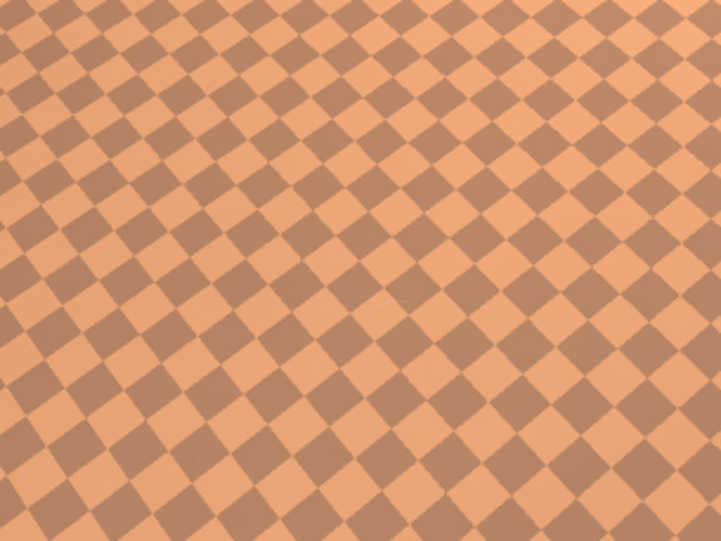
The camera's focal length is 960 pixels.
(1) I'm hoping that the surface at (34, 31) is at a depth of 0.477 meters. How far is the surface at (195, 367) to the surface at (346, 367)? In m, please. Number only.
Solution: 0.043
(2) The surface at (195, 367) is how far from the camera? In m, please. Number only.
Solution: 0.285
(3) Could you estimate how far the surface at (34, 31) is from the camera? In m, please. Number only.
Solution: 0.365
